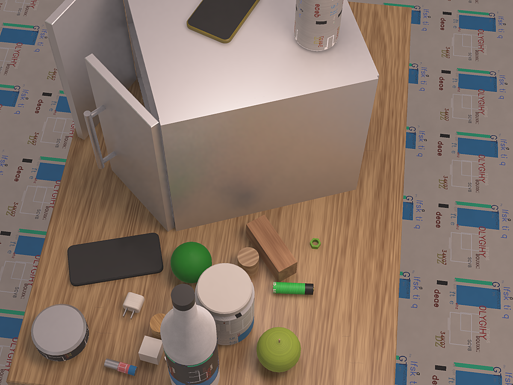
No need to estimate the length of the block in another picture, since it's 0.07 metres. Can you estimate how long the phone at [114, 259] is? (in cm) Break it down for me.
Distance from the camera ≈ 147.8 cm
Opposite edges: (69, 266), (161, 252)
Apparent size = √((161 - 69)² + (266 - 252)²) = 93 px
Focal length ≈ 900 px
Physical size = distance from the camera × apparent size / focal length = 147.8 × 93 / 900 = 15.3 cm
